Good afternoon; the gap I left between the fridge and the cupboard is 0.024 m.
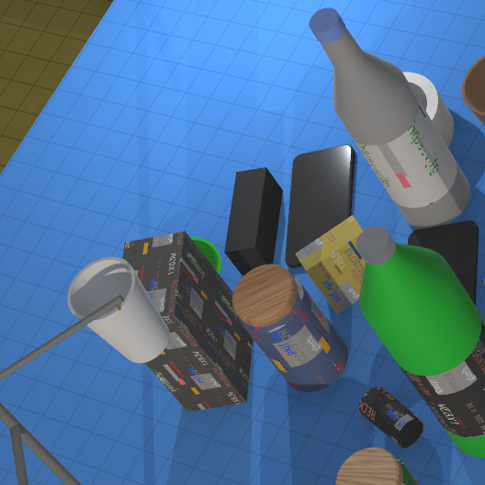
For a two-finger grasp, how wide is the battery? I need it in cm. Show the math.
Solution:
Depth: about 228.6 cm
Edge pixels: (380, 430), (402, 404)
Size in the image = sqrt((402 - 380)^2 + (430 - 404)^2) = 34 px
Focal length: about 2380 px
True size = depth * size in the image / focal length = 228.6 * 34 / 2380 = 3.3 cm
